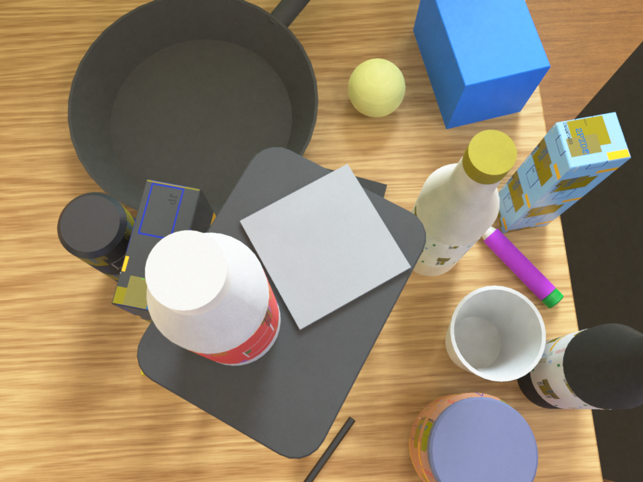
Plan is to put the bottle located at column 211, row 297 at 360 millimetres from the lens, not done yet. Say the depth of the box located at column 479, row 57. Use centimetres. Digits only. 55.9
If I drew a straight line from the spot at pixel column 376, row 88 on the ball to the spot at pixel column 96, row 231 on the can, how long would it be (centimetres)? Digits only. 28.8
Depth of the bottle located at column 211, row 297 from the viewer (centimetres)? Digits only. 22.6
